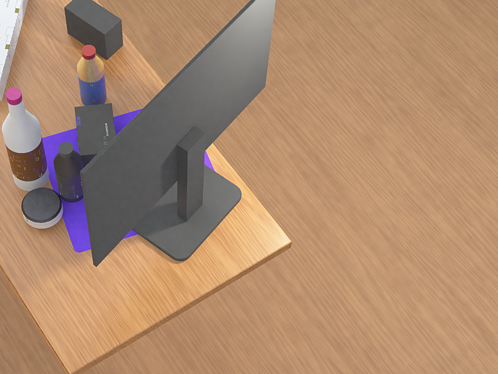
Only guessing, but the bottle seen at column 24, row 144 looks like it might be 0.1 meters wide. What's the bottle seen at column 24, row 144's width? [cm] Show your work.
Distance: about 216.0 cm
Endpoints: (4, 143), (41, 134)
Apparent span = sqrt((41 - 4)^2 + (143 - 134)^2) = 38 px
Focal length: about 1070 px
Real span = distance * apparent span / focal length = 216.0 * 38 / 1070 = 7.7 cm
